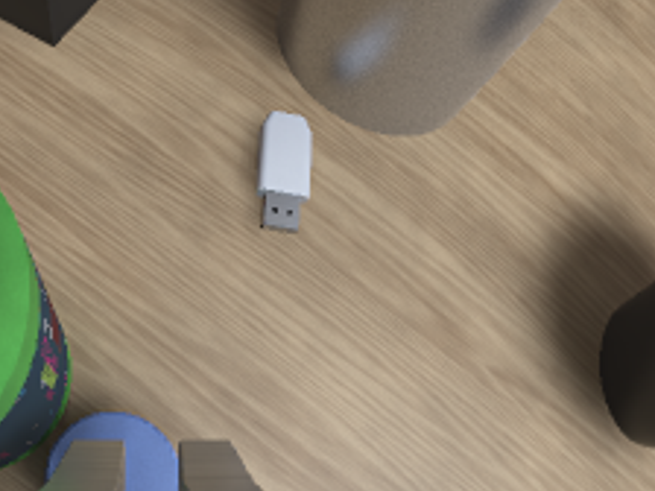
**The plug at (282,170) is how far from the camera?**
0.213 m

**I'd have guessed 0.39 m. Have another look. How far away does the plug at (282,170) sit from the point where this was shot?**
0.213 m

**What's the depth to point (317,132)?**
0.232 m

